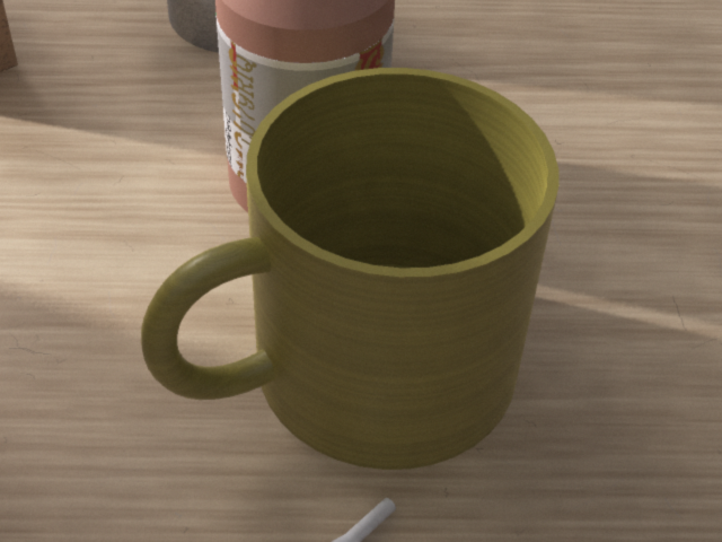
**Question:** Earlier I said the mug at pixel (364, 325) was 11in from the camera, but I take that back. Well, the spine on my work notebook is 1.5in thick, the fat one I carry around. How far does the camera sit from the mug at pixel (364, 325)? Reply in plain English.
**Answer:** The distance between the lens and the mug at pixel (364, 325) is 11.4in.

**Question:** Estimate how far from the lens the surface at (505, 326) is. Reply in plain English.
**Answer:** The camera depth at the surface at (505, 326) is 12.1in.

